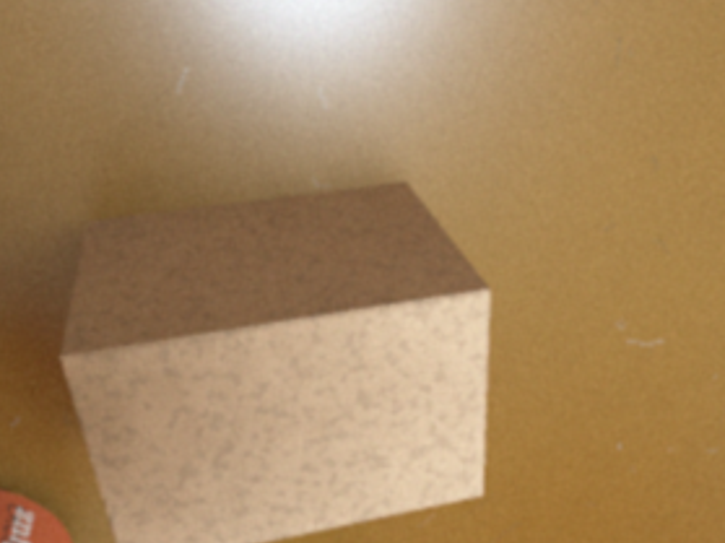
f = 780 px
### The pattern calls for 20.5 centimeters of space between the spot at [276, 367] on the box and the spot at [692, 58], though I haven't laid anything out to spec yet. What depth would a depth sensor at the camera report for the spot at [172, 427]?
17 centimeters

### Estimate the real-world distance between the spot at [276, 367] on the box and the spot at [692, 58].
16.3 centimeters

